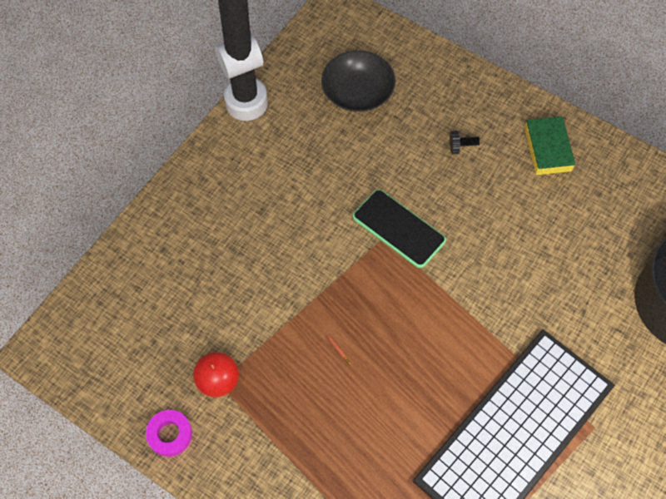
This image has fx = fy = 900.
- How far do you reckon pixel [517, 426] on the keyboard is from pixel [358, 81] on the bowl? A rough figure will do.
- Approximately 65 centimetres
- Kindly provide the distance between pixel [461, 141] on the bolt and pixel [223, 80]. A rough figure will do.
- Approximately 100 centimetres
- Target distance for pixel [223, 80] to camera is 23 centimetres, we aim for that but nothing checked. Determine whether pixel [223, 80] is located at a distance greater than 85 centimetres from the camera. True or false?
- True
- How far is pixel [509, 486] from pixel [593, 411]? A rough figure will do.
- Approximately 17 centimetres
